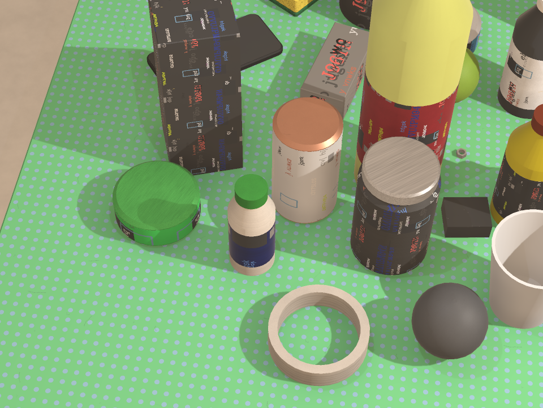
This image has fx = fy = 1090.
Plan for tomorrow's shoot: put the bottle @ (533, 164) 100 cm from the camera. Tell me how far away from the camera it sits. ~100.1 cm.
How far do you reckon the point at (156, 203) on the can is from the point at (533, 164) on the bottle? ~36 cm.
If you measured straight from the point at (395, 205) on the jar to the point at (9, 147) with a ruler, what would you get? ~144.1 cm.
